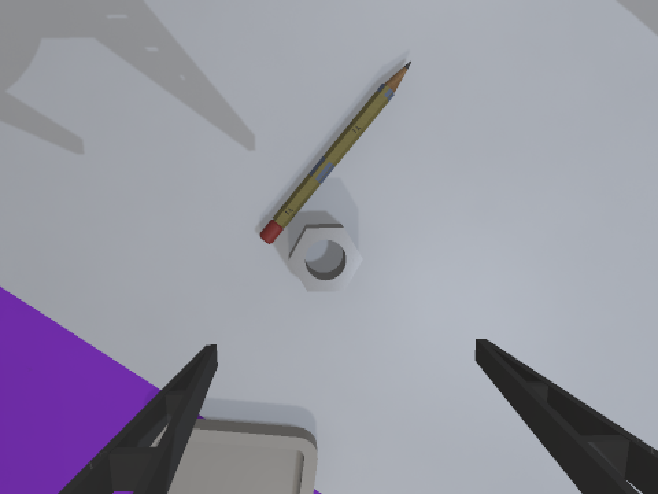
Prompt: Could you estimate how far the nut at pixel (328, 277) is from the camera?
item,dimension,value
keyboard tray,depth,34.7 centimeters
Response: Roughly 23.2 centimeters.

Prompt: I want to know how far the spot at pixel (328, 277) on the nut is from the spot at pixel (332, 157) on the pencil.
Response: Roughly 6.1 centimeters.

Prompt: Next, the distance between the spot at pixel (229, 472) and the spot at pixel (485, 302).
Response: Roughly 17.3 centimeters.

